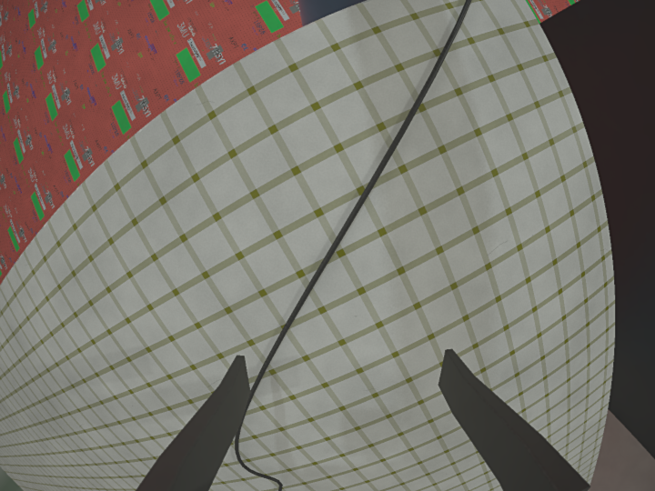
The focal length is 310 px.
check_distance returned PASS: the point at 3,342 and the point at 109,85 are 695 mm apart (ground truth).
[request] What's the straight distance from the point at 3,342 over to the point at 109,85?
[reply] 695 mm
